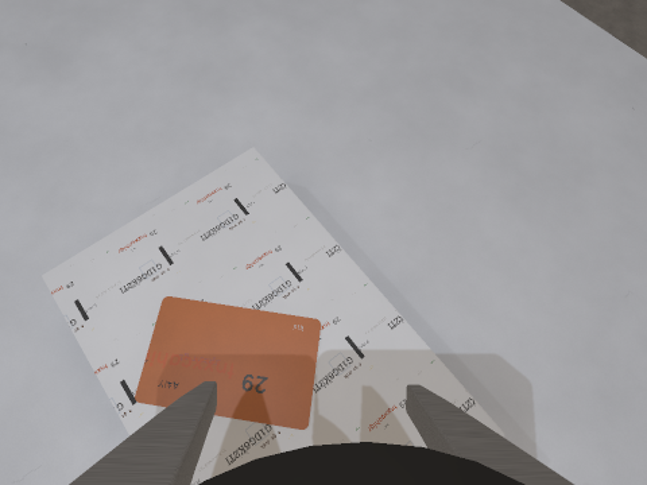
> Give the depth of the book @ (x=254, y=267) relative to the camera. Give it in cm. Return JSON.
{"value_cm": 22}
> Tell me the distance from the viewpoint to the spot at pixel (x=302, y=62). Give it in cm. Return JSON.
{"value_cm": 32.6}
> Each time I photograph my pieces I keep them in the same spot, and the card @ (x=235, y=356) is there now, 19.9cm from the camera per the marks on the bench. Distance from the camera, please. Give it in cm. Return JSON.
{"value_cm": 19.9}
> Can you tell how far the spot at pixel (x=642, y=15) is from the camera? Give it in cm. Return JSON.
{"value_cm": 184.3}
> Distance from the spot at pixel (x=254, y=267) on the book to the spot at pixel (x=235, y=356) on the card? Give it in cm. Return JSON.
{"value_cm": 4.9}
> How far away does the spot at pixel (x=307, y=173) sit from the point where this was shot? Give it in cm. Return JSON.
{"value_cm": 28.4}
